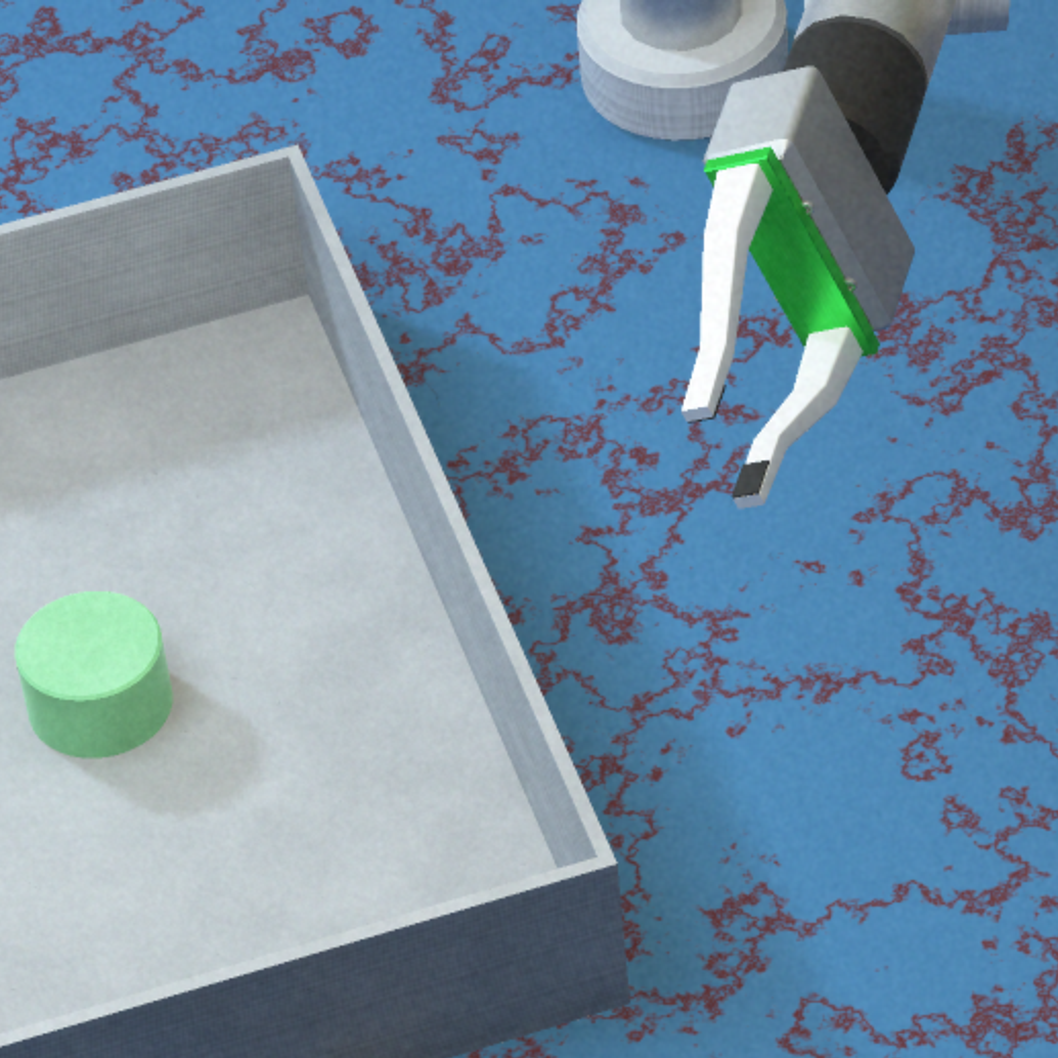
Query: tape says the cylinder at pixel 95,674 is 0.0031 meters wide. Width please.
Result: 0.0031 meters can't be right. It looks like about 0.05 meters.
